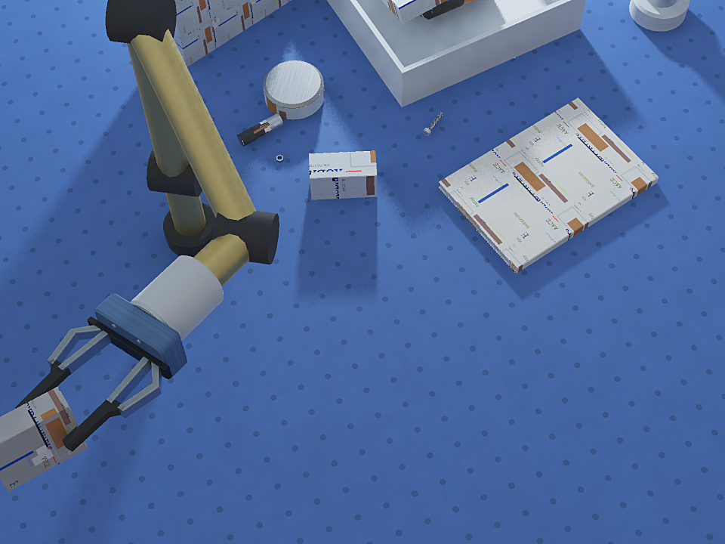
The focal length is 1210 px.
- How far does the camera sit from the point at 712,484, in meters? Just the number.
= 1.43
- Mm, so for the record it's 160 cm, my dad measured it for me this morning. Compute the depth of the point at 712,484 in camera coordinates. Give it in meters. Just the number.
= 1.6
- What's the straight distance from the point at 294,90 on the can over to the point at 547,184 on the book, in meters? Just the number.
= 0.42
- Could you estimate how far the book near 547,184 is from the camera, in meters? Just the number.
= 1.83
